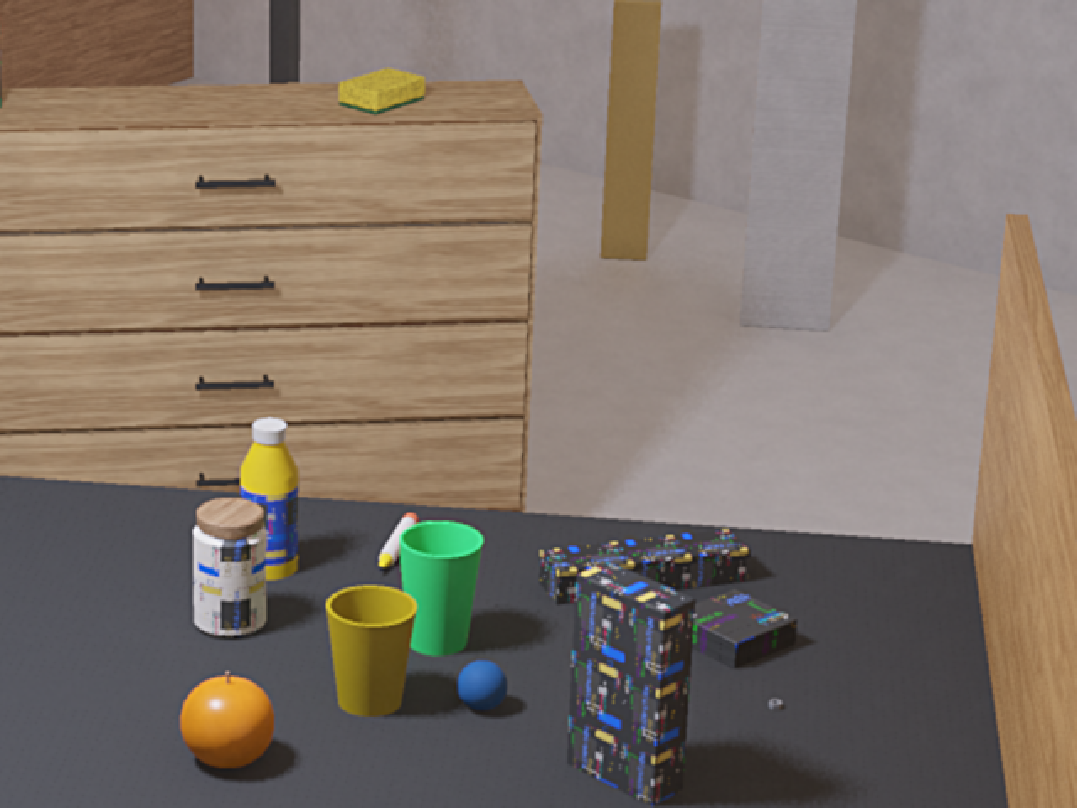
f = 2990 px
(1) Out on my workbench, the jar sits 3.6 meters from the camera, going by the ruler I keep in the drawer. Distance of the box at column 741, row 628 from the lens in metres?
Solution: It's 3.6 meters away.
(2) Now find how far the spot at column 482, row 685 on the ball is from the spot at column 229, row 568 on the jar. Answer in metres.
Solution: I get 0.4 meters.
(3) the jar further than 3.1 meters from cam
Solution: Yes
